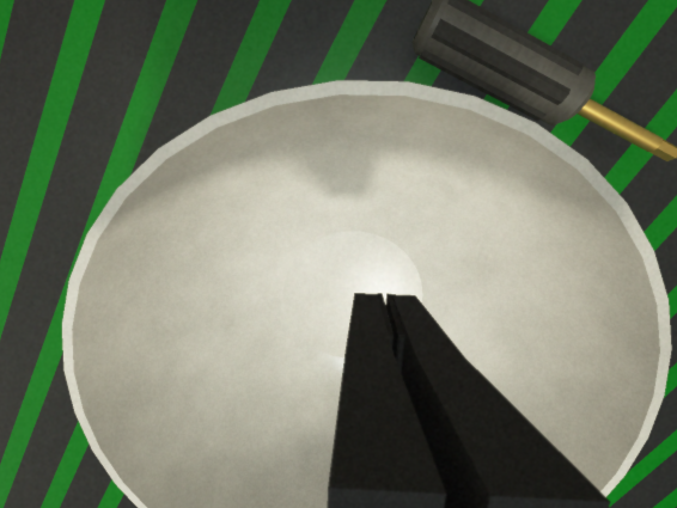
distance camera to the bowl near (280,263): 6.7 inches.
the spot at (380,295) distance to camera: 3.6 inches.
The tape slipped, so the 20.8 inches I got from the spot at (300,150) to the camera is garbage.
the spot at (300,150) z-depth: 4.7 inches.
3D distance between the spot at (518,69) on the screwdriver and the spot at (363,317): 4.5 inches.
